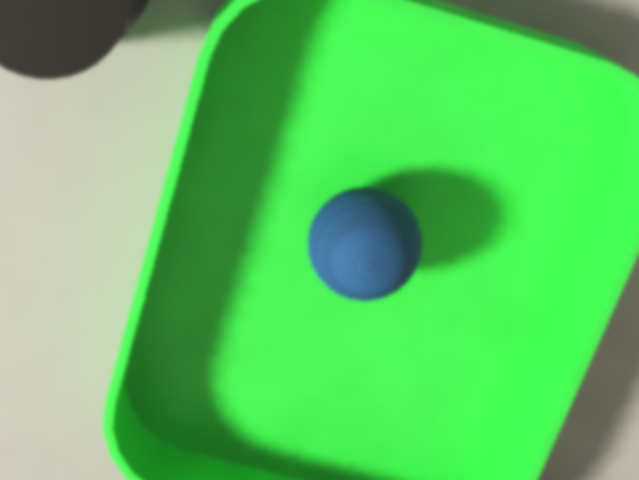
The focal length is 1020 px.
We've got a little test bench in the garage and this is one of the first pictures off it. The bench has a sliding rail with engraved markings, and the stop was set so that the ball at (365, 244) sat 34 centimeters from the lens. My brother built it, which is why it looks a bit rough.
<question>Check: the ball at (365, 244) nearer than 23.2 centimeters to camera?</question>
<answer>No.</answer>
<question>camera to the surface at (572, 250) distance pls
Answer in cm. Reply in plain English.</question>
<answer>It's 38.6 centimeters away.</answer>
